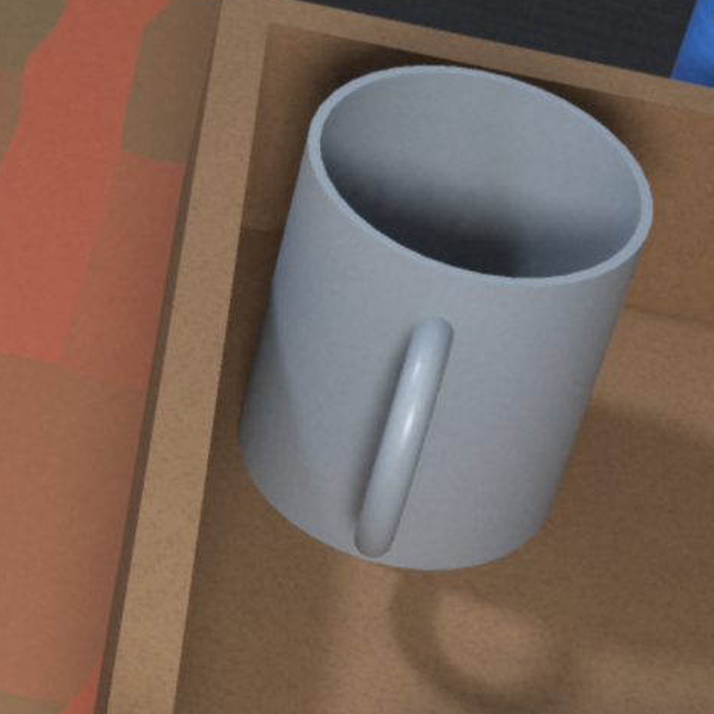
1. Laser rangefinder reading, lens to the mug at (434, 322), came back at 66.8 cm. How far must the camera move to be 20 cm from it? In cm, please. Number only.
46.8
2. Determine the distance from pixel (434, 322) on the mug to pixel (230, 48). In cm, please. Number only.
12.5
